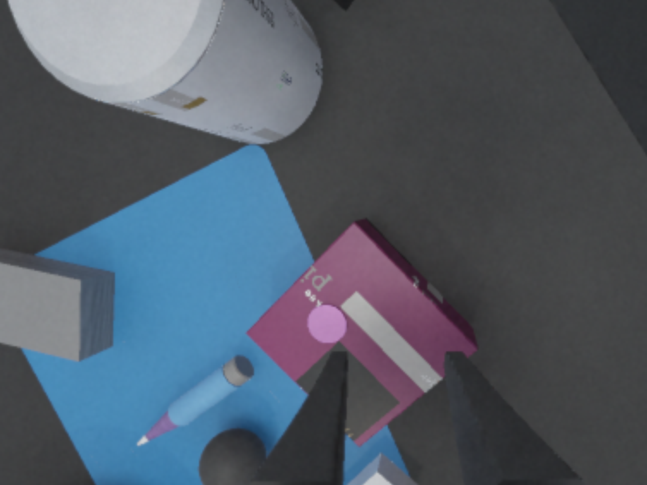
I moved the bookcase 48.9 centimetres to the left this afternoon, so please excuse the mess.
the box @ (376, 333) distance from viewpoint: 19.9 centimetres.
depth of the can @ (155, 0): 13.2 centimetres.
